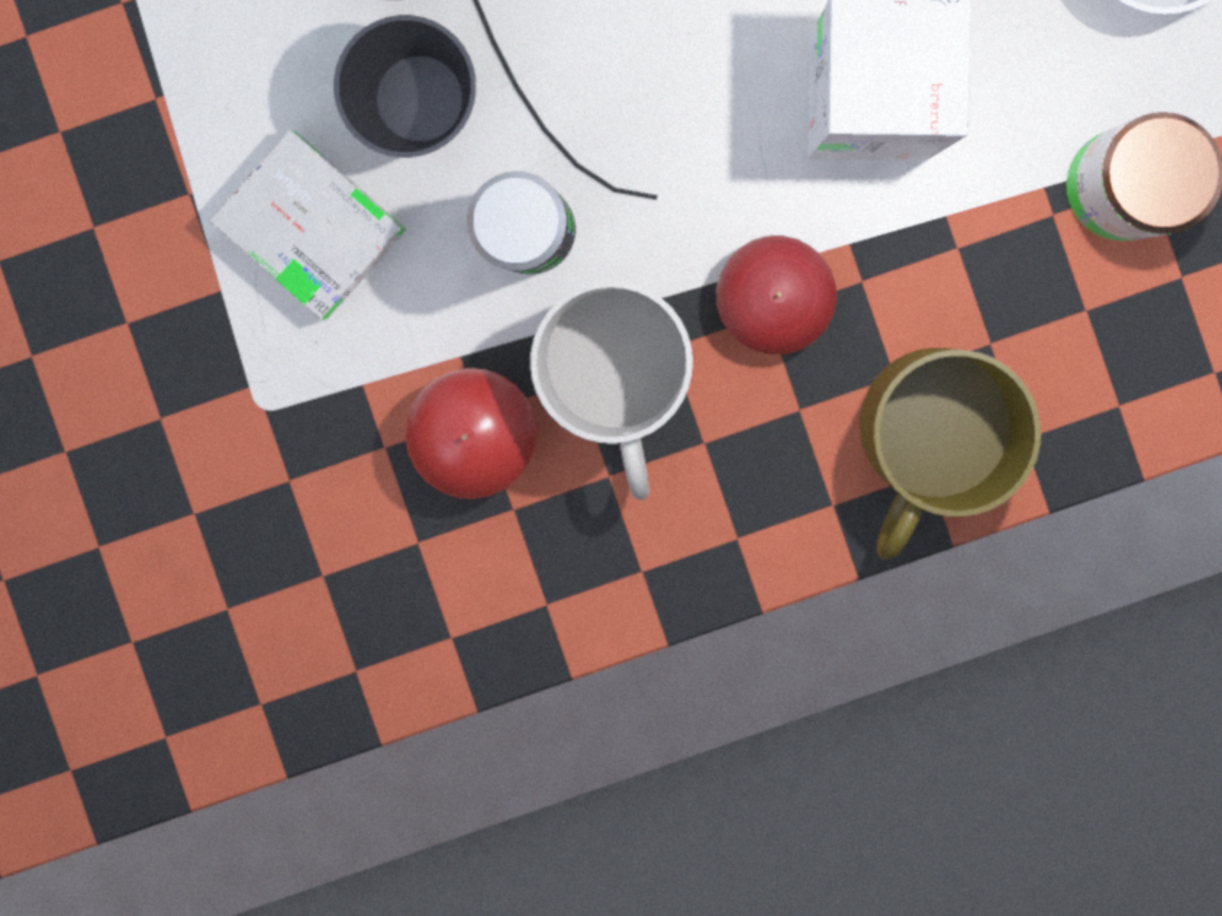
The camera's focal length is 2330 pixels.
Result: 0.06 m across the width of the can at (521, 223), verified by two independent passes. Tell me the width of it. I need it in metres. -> 0.06 m
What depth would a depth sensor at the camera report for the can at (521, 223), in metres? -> 1.29 m
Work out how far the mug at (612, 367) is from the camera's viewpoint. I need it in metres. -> 1.42 m
